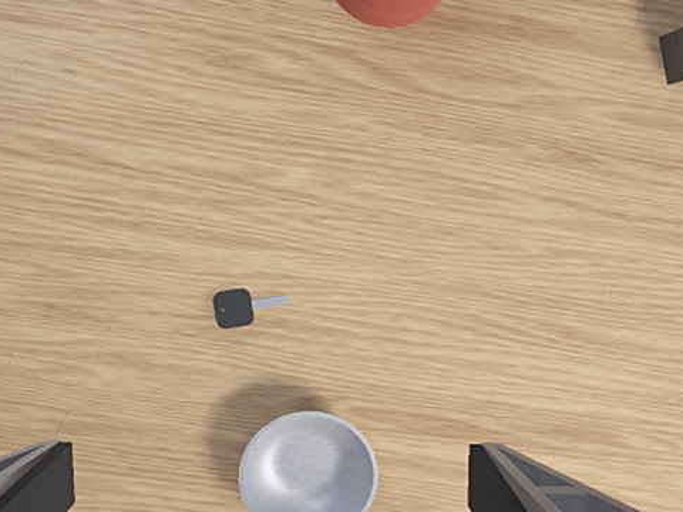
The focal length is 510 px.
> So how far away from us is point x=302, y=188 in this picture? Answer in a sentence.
I'd say 35.2 cm.
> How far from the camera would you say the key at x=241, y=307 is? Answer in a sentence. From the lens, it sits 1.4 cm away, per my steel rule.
That 1.4 cm doesn't fit this picture. I'd estimate 35.6 cm.
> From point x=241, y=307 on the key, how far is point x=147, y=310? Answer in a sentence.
That's roughly 6.7 cm.
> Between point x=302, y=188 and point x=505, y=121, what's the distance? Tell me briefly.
Approximately 14.8 cm.
